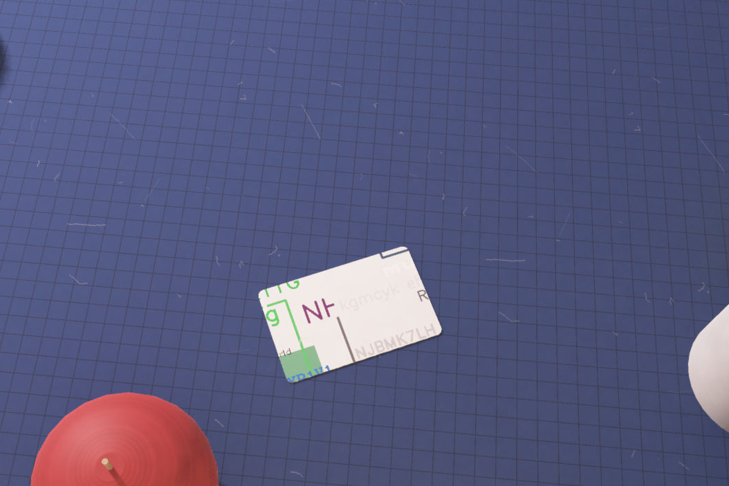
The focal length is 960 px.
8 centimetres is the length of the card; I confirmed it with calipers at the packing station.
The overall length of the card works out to 8 centimetres.
